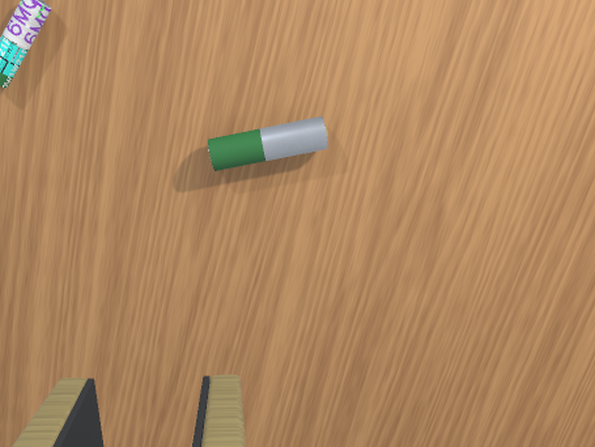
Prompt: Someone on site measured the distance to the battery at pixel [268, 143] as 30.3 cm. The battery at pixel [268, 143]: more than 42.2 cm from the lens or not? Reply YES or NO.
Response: NO

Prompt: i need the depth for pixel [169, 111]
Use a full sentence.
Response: The camera is separated from pixel [169, 111] by 31.3 cm.

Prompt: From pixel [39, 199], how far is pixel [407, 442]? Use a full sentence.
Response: Measured point to point, pixel [39, 199] and pixel [407, 442] are 28.9 cm apart.

